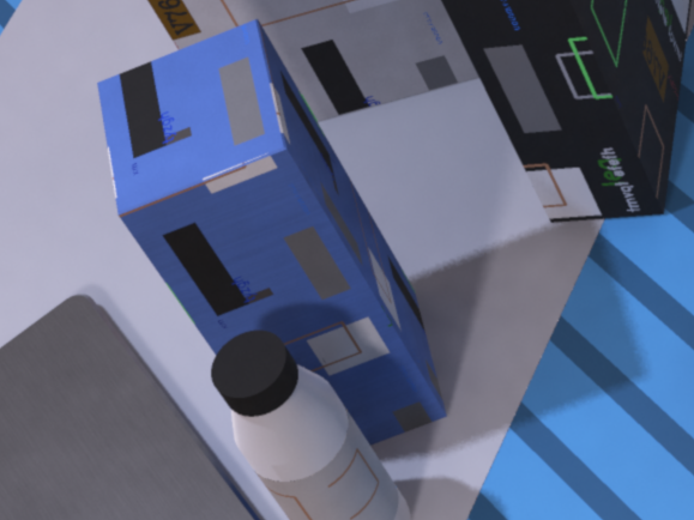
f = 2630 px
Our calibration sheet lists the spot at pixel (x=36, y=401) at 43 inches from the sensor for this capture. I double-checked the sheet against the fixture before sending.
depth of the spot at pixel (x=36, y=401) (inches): 43
